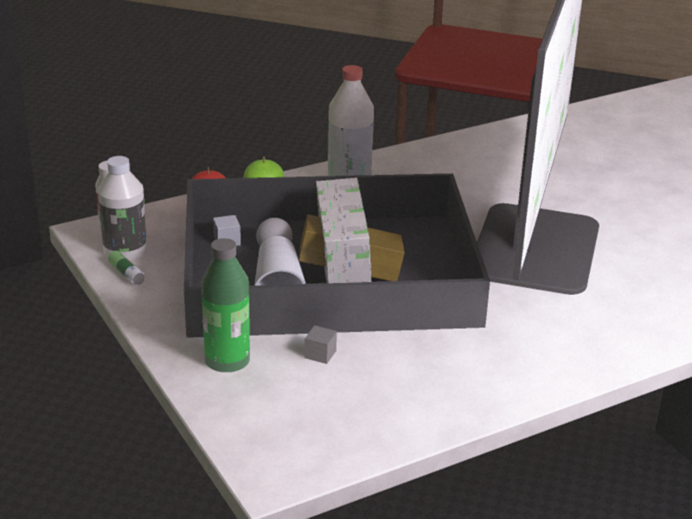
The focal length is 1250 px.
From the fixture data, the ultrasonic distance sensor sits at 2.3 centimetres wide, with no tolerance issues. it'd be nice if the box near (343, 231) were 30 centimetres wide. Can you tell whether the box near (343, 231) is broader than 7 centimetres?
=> nope
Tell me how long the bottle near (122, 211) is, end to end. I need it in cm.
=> 15 centimetres
